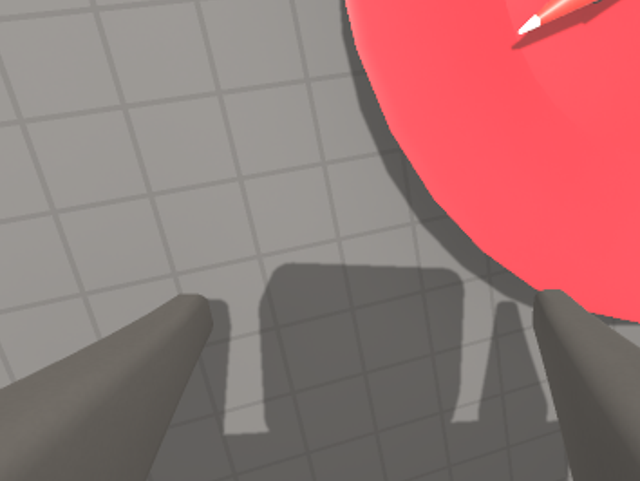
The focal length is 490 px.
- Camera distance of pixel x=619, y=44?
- 104 mm, roughly.
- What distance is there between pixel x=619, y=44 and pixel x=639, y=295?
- It comes to 61 mm.
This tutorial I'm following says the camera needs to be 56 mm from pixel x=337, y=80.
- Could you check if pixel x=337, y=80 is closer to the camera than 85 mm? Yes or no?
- no
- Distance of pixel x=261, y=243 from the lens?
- Looks like 117 mm.
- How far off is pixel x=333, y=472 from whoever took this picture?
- Somewhere near 136 mm.
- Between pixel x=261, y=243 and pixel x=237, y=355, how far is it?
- Roughly 29 mm.
